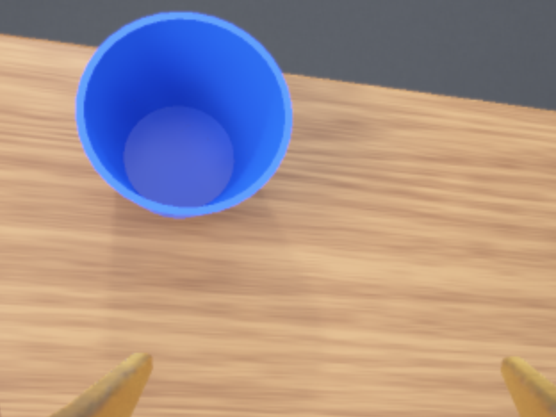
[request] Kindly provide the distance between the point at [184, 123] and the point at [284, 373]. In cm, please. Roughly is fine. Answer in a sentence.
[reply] As the crow flies, the point at [184, 123] to the point at [284, 373] is 13 centimeters.
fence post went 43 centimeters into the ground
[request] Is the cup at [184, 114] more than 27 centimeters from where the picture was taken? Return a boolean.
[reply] True
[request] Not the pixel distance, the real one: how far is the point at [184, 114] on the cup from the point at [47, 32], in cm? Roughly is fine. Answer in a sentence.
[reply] The segment joining the point at [184, 114] on the cup and the point at [47, 32] has a length of 92 centimeters.
